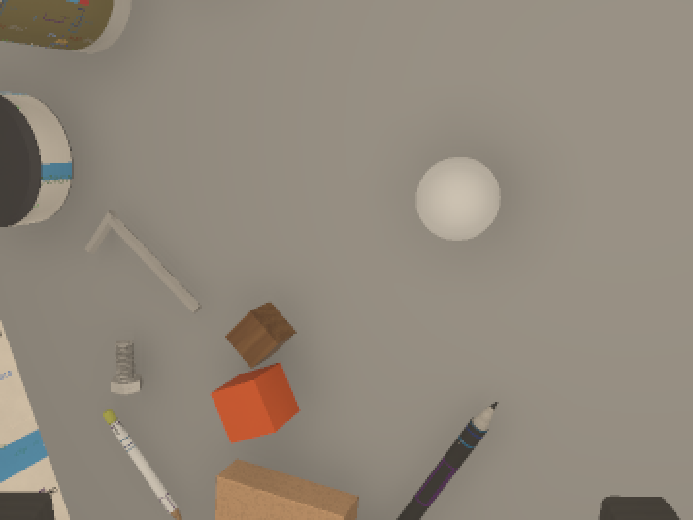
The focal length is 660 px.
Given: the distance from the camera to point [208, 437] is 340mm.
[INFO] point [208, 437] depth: 340mm
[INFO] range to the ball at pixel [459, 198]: 239mm
